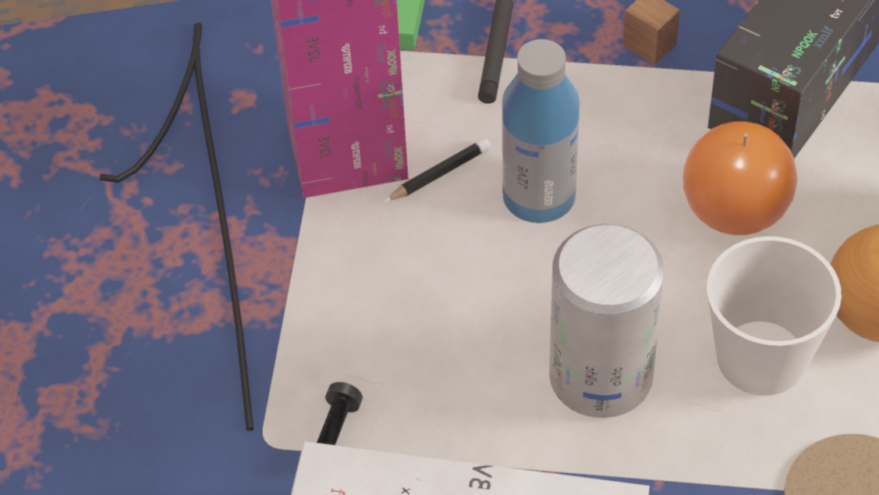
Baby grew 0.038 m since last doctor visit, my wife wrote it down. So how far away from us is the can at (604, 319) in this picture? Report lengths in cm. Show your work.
True size ≈ 6.4 cm
Edges: (550, 319), (658, 322)
Size in pixels = √((658 - 550)² + (322 - 319)²) = 108 px
Focal length ≈ 2070 px
Distance = focal length · true size / size in pixels = 2070 · 6.4 / 108 = 122.7 cm
